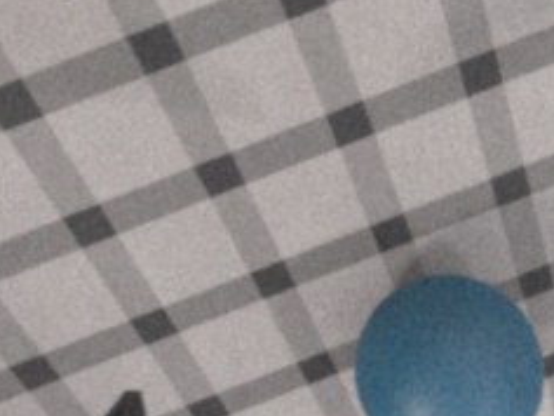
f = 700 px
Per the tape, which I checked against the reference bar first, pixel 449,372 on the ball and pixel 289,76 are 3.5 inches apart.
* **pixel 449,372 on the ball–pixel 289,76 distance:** 3.5 inches
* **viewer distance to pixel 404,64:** 7.5 inches
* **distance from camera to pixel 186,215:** 8.2 inches
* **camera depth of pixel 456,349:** 7.2 inches
